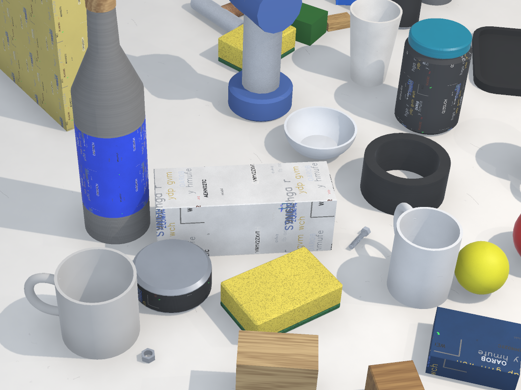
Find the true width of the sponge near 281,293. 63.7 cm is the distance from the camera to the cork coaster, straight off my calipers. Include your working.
Distance ≈ 102.8 cm
Endpoints: (267, 262), (295, 327)
Size in the image = √((295 - 267)² + (327 - 262)²) = 71 px
Focal length ≈ 990 px
Real size = distance × size in the image / focal length = 102.8 × 71 / 990 = 7.4 cm
